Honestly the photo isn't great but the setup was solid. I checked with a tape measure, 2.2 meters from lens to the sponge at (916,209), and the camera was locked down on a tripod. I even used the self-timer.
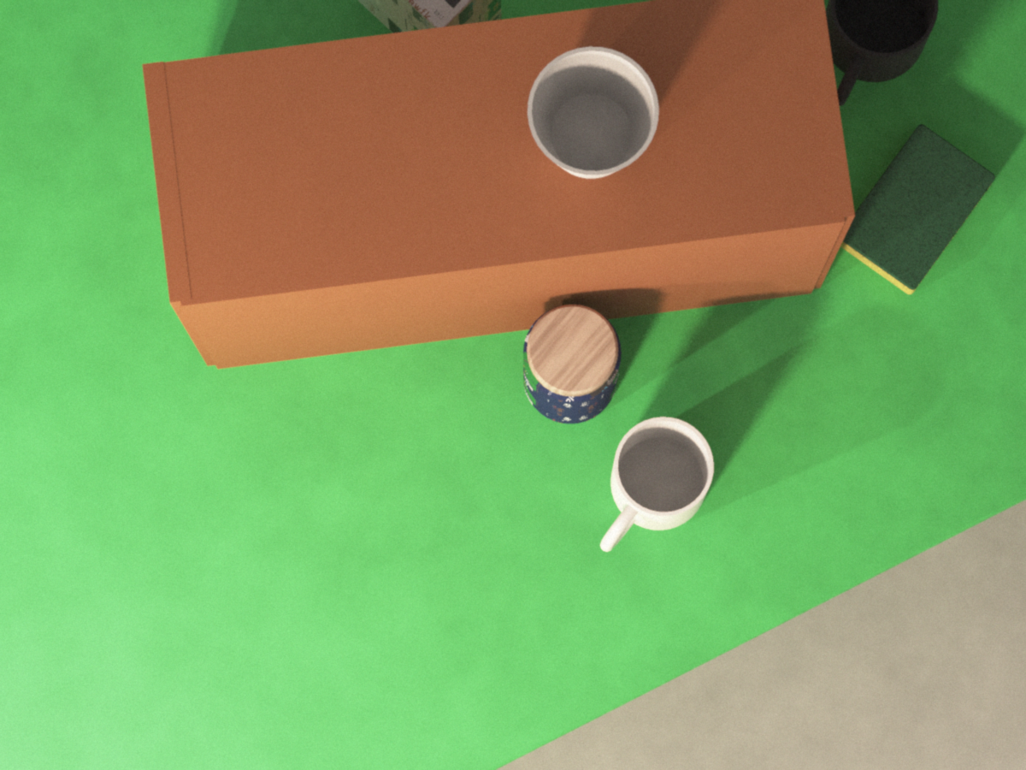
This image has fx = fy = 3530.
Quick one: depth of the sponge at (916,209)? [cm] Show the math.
Depth = 220.0 cm (from the question)
So the depth is 220.0 cm.
